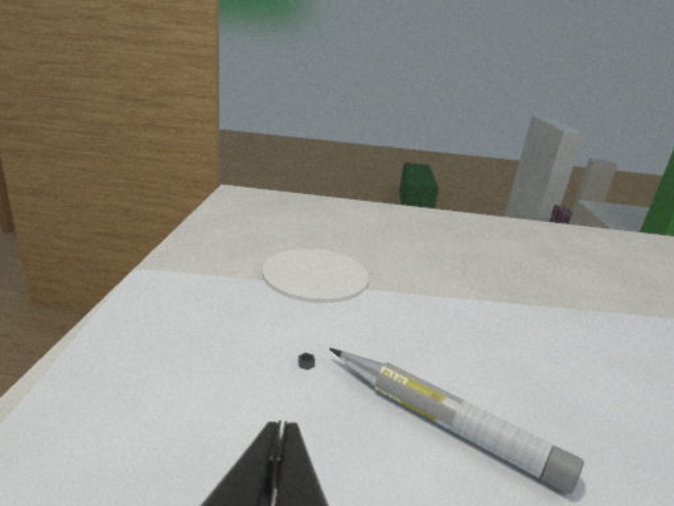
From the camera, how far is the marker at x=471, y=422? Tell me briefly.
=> Looks like 238 millimetres.
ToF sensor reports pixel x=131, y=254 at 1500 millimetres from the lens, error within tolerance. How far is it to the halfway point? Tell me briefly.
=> It works out to 750 millimetres.
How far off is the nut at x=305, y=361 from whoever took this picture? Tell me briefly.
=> That's 274 millimetres.
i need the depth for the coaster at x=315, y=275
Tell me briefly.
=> The camera is 374 millimetres from the coaster at x=315, y=275.
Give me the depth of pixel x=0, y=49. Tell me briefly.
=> The depth is 1259 millimetres.
